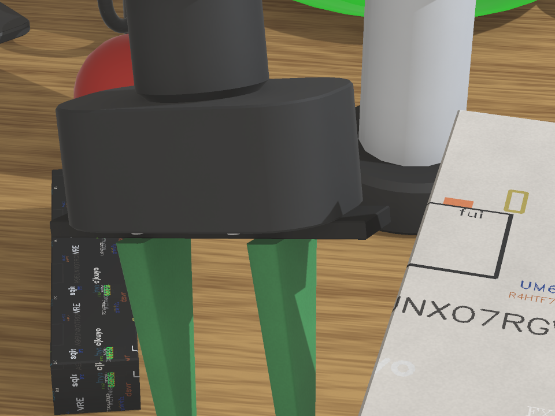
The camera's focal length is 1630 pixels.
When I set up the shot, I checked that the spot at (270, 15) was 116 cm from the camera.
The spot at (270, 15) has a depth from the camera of 116 cm.
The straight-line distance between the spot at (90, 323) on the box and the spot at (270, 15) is 42 cm.
